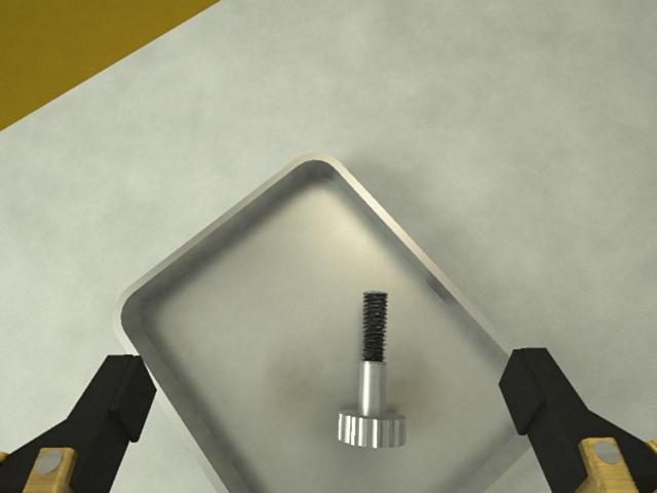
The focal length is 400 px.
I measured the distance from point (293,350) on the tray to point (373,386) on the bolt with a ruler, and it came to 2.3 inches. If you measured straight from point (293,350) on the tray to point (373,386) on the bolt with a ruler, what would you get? 2.3 inches
